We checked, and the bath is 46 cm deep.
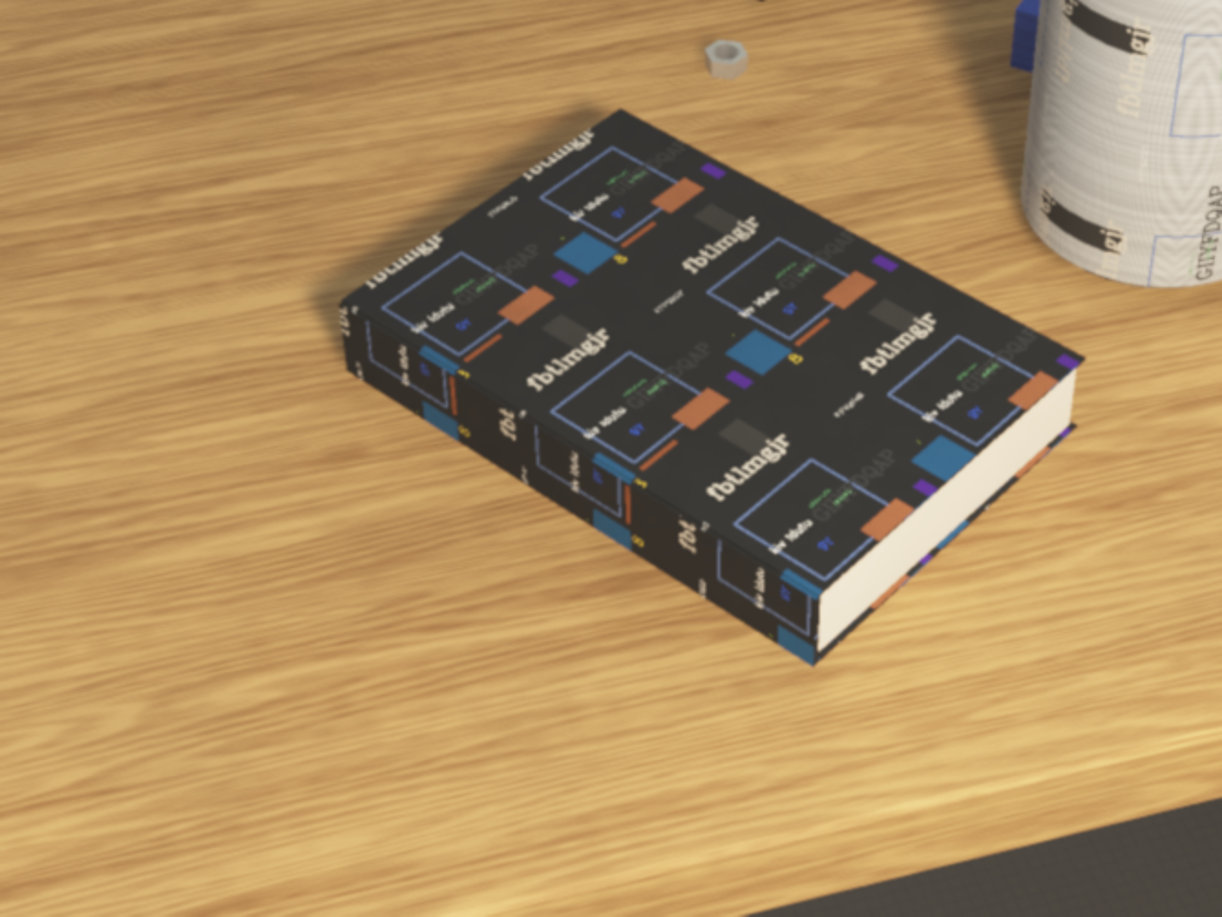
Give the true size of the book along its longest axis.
close to 18.1 cm
